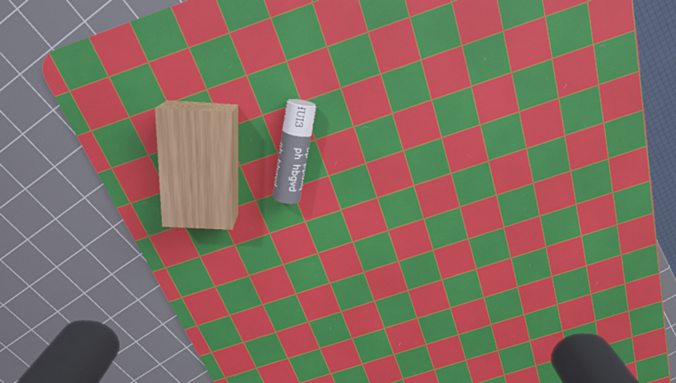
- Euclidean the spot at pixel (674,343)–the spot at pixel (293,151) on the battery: 0.352 metres
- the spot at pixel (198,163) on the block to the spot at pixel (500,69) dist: 0.198 metres
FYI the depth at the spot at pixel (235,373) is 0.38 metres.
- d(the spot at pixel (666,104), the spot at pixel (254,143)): 1.345 metres
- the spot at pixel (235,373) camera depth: 0.38 metres
